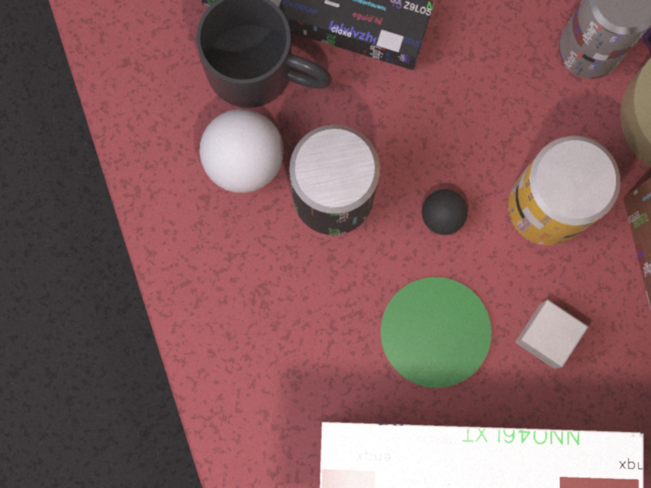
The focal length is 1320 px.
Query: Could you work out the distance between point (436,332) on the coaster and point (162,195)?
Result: Approximately 24.9 cm.
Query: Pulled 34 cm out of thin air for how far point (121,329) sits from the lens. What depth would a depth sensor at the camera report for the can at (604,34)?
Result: Approximately 97.4 cm.
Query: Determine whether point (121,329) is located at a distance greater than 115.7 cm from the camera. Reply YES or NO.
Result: YES.
